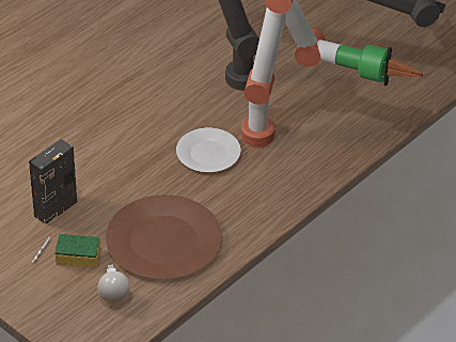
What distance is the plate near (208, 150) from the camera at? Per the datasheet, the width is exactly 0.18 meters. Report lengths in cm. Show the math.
Real span = 18.0 cm, as given
Opposite edges: (176, 150), (239, 150)
Span in the image = 239 − 176 = 63 px
Focal length ≈ 1680 px
Distance from the camera = focal length × real span / span in the image = 1680 × 18.0 / 63 = 480.0 cm
